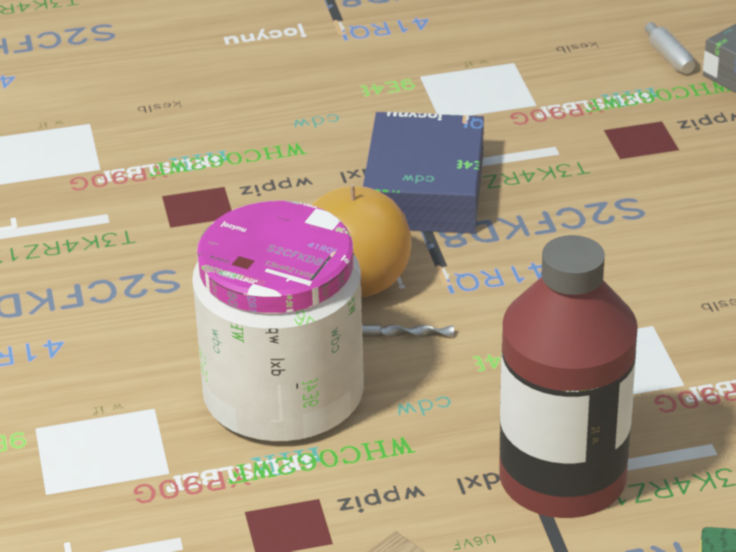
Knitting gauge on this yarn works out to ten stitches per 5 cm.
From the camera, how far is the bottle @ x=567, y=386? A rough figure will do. 103 cm.
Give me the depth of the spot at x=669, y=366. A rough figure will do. 118 cm.
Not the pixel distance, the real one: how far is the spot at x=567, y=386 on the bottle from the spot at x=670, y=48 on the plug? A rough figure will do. 44 cm.
